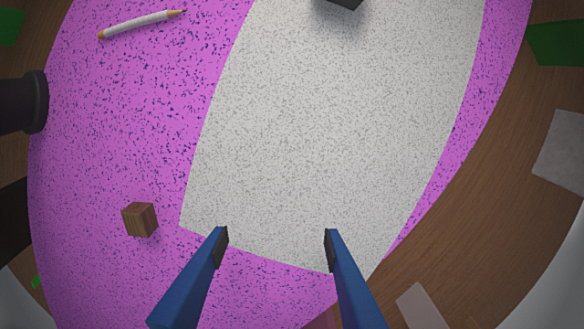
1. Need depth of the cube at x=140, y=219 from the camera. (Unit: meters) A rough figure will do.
0.17m.
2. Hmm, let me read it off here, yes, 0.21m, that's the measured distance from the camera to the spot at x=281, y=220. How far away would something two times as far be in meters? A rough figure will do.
0.42m.
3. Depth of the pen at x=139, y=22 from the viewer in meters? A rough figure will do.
0.14m.
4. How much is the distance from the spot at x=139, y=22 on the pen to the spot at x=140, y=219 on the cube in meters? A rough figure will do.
0.19m.
